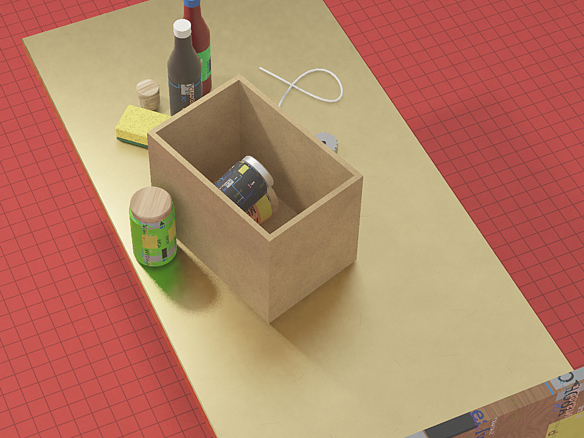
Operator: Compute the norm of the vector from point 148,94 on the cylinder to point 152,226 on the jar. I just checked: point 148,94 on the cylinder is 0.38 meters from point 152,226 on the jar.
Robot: 0.38 meters
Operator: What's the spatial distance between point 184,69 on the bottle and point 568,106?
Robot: 1.41 meters
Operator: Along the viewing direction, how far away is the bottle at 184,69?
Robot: 2.75 meters
